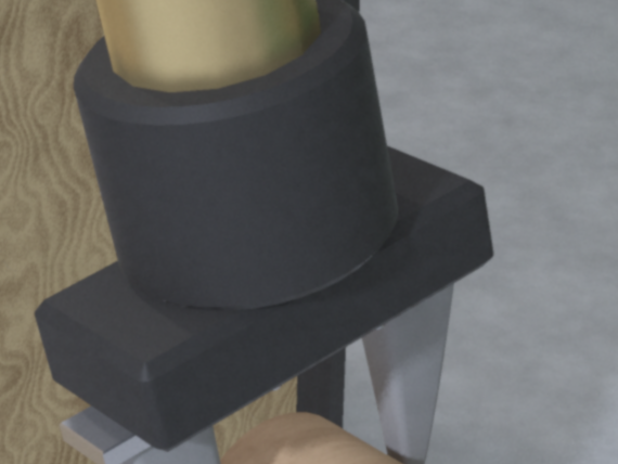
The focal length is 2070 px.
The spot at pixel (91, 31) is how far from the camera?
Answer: 0.917 m
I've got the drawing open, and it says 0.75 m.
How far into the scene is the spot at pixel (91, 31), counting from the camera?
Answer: 0.75 m
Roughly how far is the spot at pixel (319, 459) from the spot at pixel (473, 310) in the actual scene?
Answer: 1.368 m
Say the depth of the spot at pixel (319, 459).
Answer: 0.453 m
